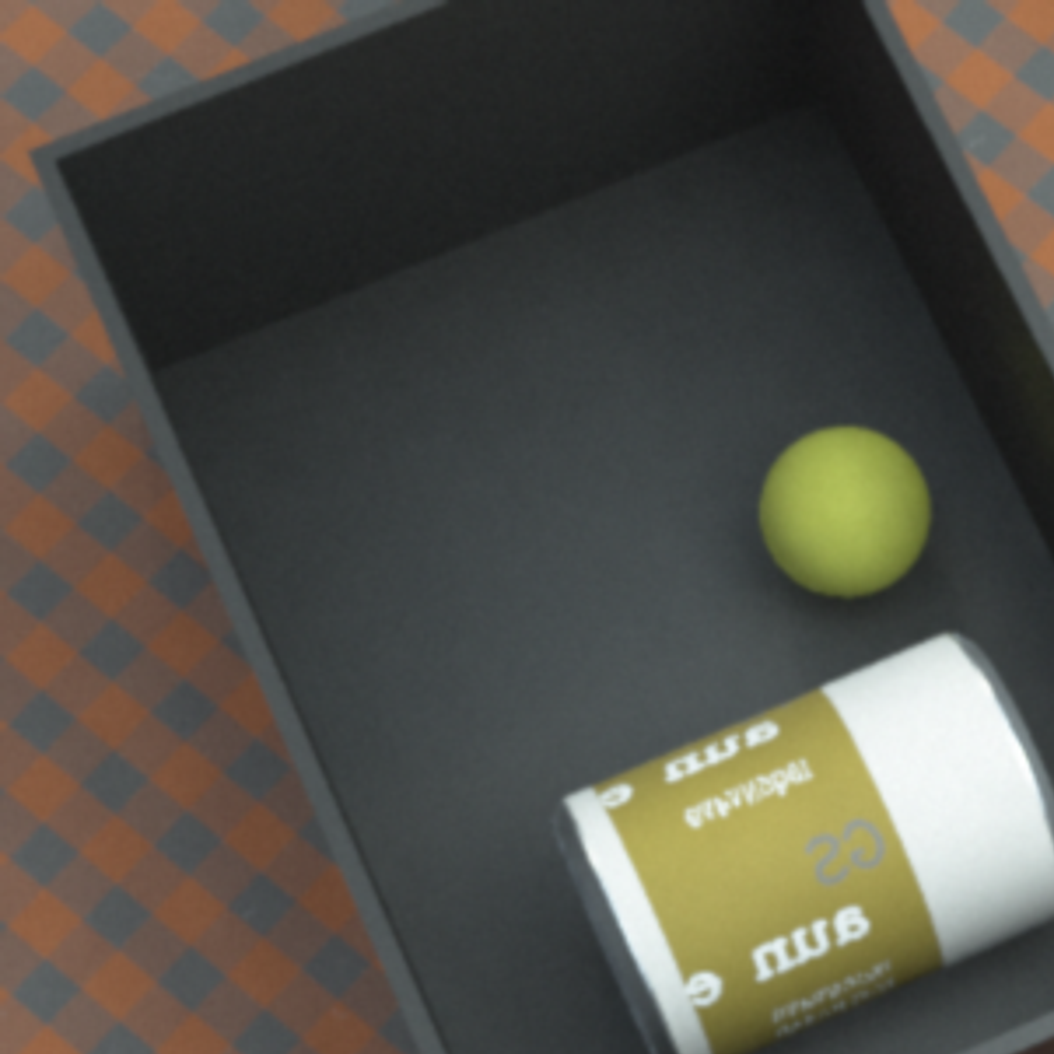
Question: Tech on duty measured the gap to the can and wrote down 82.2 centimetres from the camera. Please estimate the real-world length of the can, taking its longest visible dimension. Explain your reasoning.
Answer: Distance ~ 82.2 cm (from the question)
Opposite edges: (603, 950), (1039, 756)
Size in the image = sqrt((1039 - 603)**2 + (950 - 756)**2) = 477 px
Focal length ~ 4400 px
Physical size = distance * size in the image / focal length = 82.2 * 477 / 4400 = 8.9 cm
